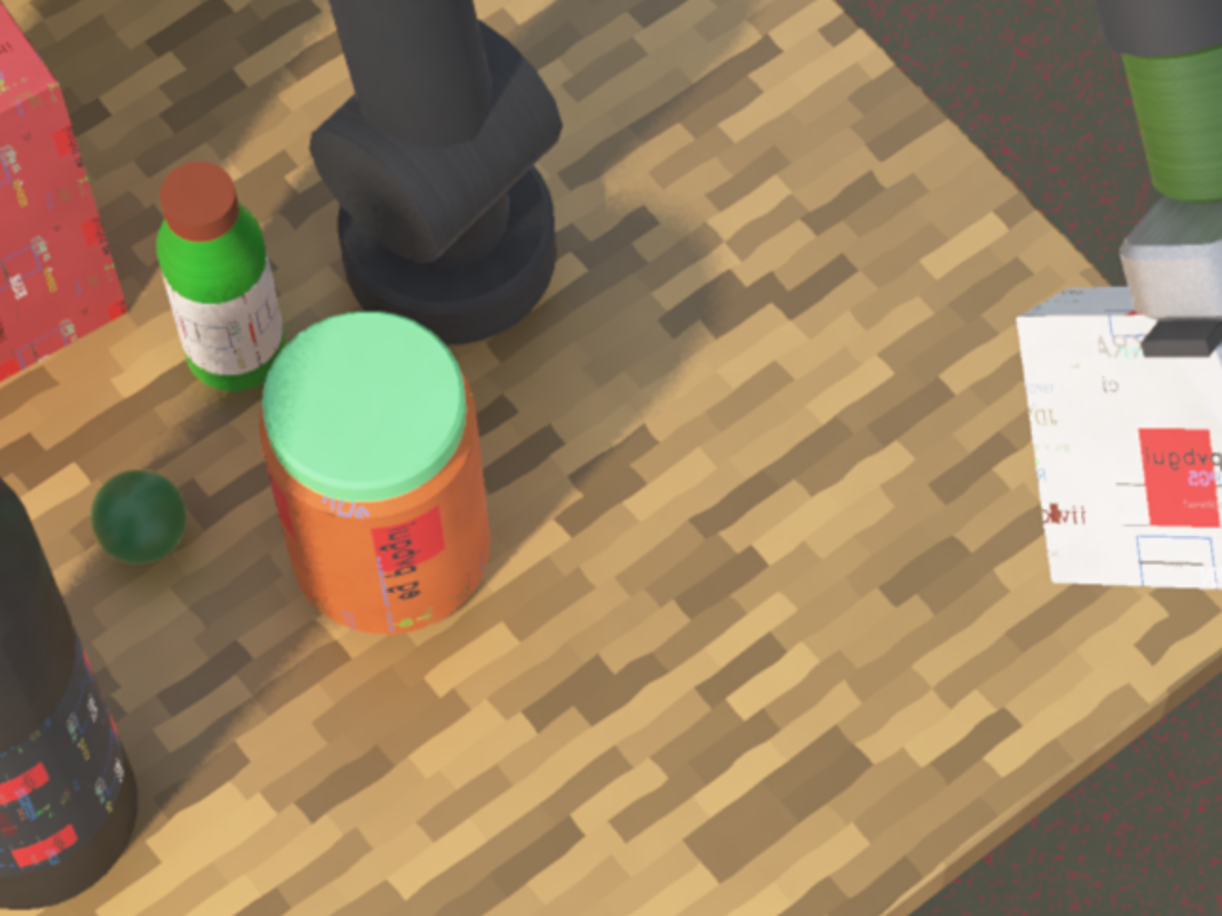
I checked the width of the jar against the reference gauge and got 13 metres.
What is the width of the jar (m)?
That 13 metres doesn't fit this picture. I'd estimate 0.08 metres.
